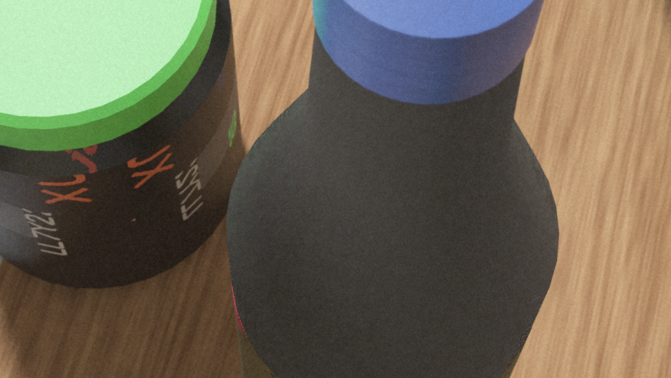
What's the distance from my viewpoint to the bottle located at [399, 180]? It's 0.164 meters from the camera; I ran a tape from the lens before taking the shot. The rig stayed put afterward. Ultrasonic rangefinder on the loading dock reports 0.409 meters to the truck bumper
0.164 meters
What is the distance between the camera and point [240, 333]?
0.228 meters
